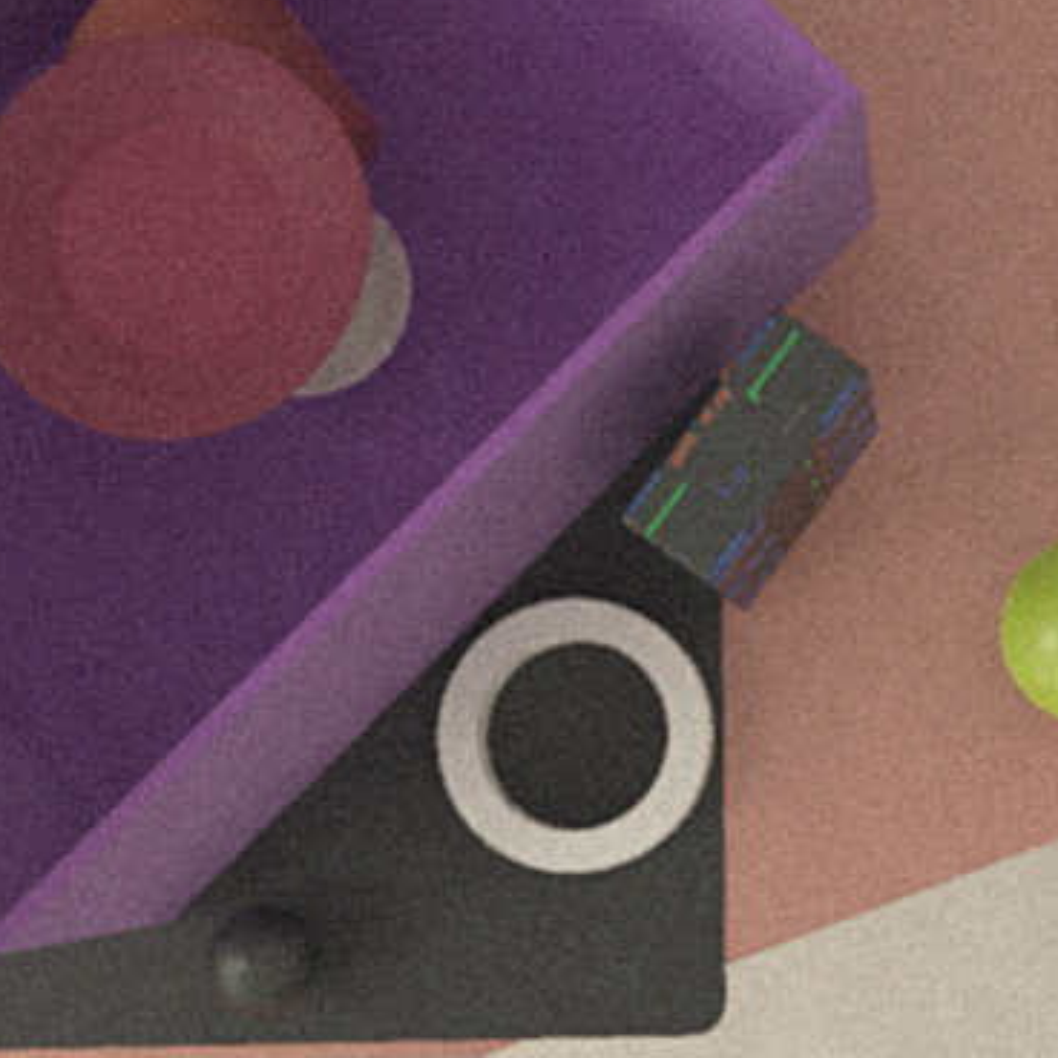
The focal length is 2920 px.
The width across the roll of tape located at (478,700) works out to 11 cm.
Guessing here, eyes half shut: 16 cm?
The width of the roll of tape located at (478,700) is 11 cm.
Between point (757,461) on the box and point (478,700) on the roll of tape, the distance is 21 cm.
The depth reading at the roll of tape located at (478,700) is 115 cm.
